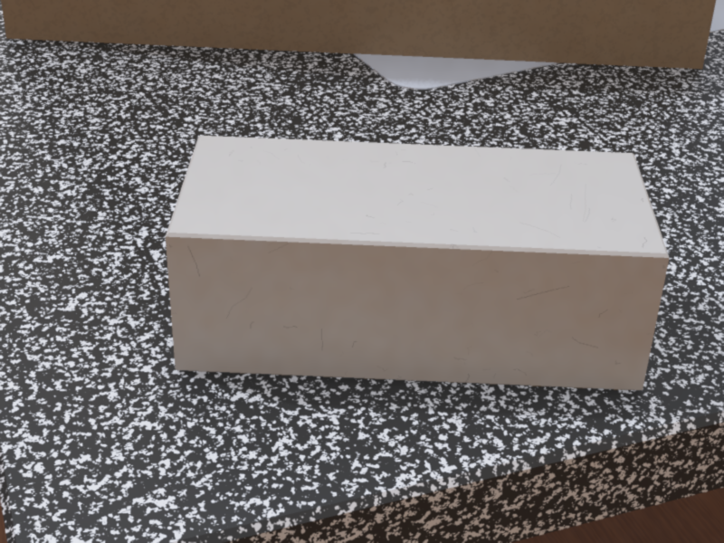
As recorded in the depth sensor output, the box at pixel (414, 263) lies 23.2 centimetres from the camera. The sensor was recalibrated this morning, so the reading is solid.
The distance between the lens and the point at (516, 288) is 23.4 centimetres.
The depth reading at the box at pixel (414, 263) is 23.2 centimetres.
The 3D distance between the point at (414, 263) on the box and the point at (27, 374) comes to 8.5 centimetres.
